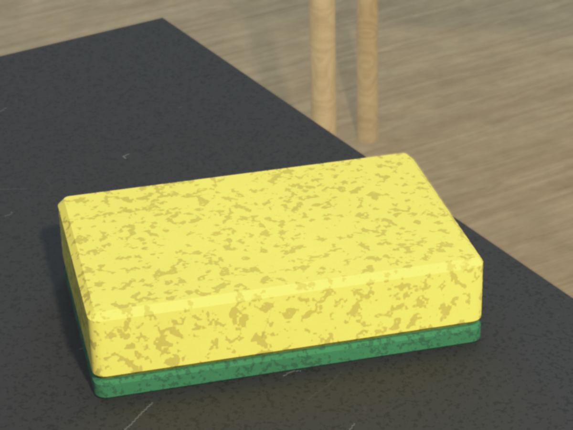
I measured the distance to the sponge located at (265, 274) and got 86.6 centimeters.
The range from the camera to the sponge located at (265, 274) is 86.6 centimeters.
